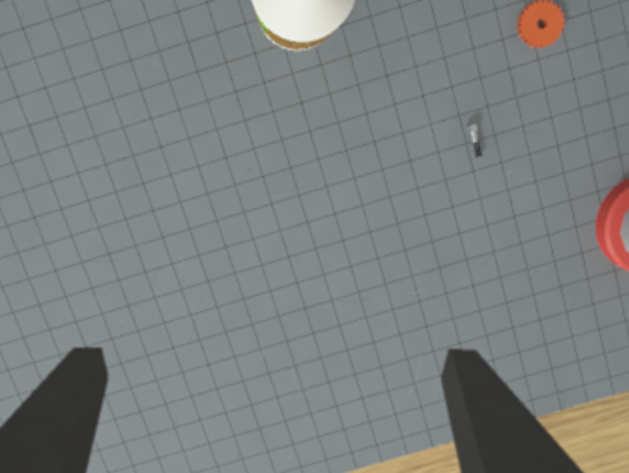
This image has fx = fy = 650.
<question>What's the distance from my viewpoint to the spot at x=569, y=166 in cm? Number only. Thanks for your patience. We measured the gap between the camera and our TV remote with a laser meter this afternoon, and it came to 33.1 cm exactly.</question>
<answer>58.3</answer>
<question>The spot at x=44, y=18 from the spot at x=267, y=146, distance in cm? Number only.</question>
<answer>21.3</answer>
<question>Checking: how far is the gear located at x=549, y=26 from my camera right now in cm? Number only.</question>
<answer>54.8</answer>
